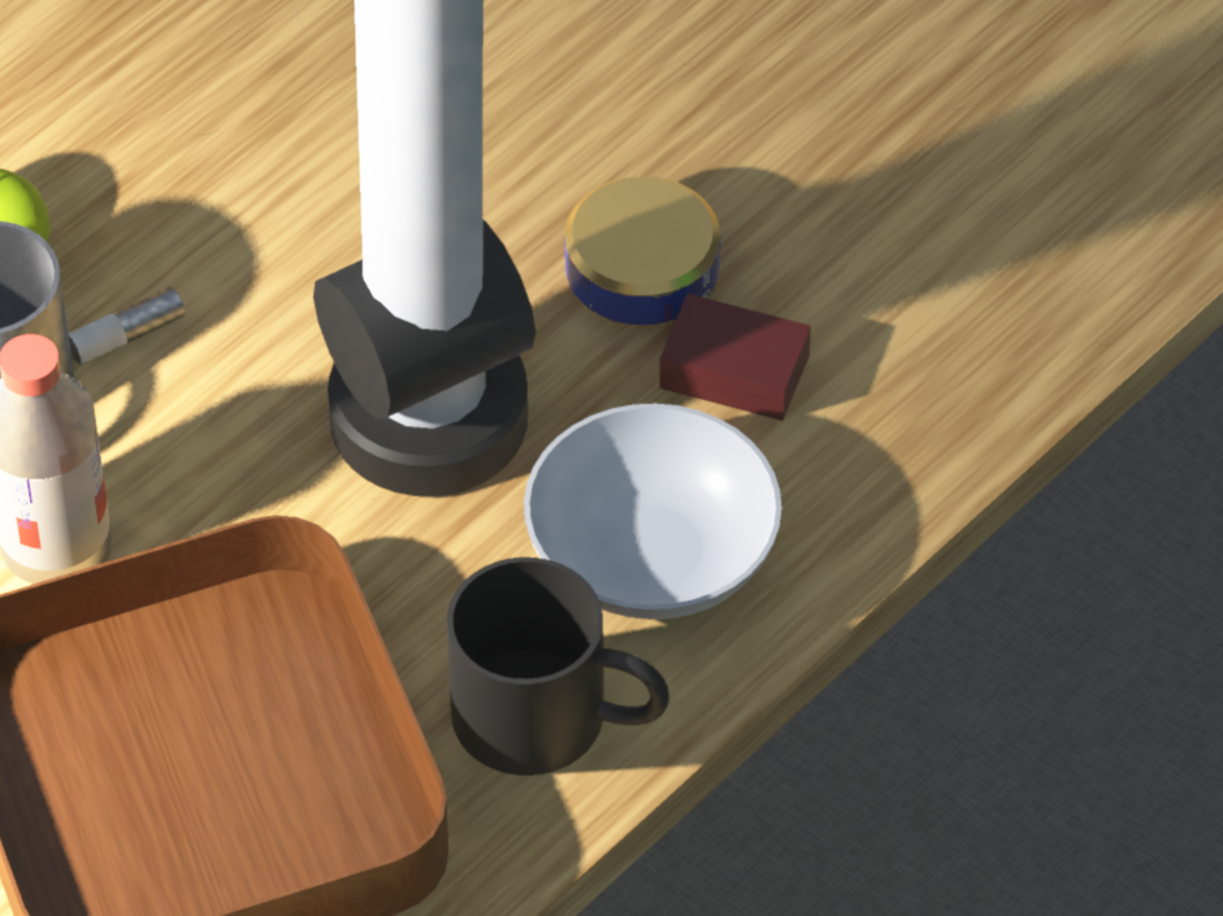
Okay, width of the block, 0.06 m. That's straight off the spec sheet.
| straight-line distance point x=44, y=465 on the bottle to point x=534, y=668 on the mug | 0.22 m |
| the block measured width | 0.06 m |
